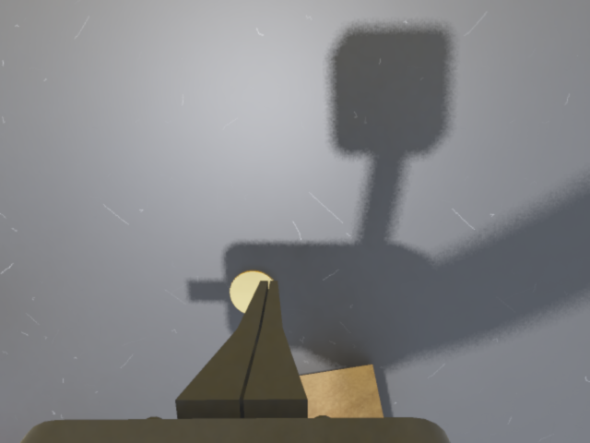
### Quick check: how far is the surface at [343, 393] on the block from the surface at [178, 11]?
about 18 cm

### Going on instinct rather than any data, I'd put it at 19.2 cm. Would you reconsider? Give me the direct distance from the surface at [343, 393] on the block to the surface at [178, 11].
about 18 cm

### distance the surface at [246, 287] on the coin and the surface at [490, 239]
about 11.5 cm

